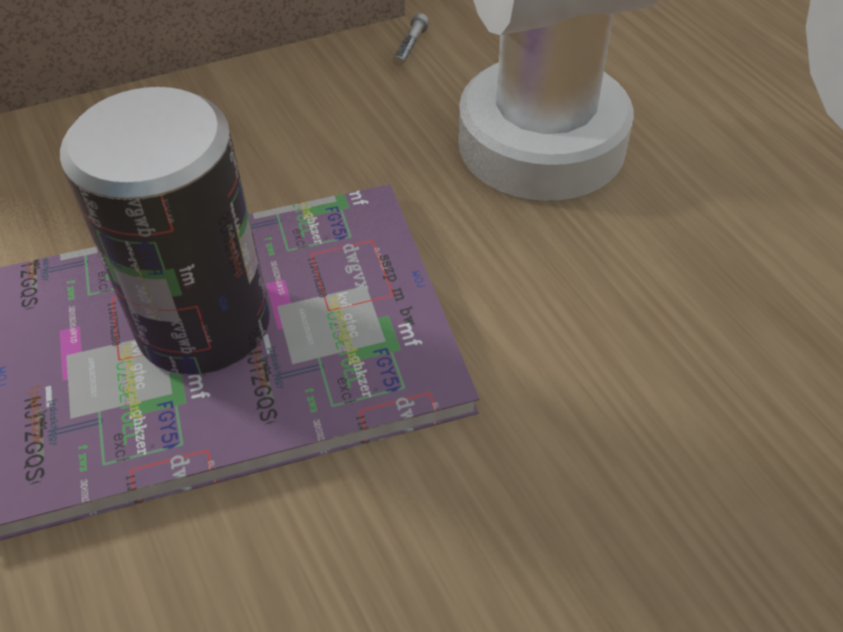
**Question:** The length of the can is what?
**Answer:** 0.131 m.

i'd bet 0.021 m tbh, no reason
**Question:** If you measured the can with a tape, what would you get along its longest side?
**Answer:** 0.131 m.

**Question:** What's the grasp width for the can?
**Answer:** 0.064 m.

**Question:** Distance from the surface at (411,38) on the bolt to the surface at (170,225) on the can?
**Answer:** 0.315 m.

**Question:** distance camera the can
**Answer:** 0.348 m.

